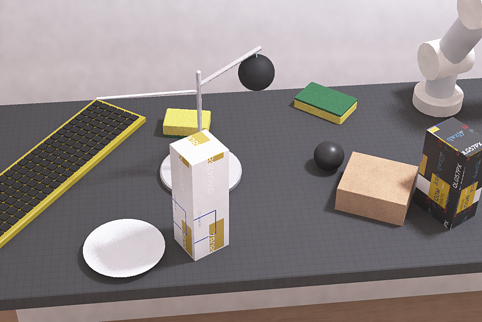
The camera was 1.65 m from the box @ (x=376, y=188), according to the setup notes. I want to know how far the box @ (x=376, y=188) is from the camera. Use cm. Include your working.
Distance: about 165.0 cm (as stated)
So the depth is 165.0 cm.
